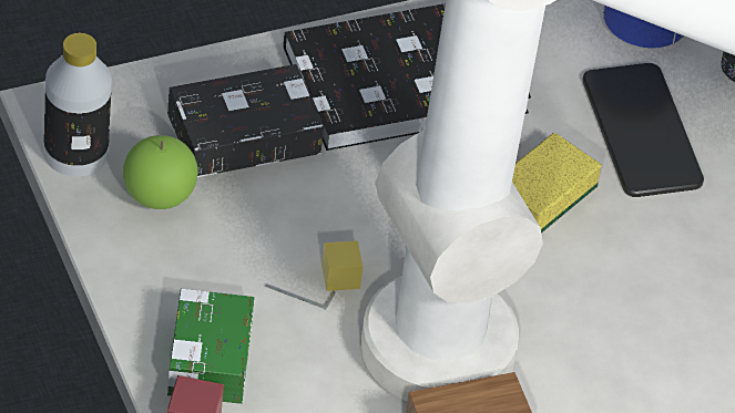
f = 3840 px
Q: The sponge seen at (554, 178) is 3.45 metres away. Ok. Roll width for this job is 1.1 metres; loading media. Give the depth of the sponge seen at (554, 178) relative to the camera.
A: 3.45 metres.
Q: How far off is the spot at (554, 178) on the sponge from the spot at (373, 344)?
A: It comes to 0.26 metres.
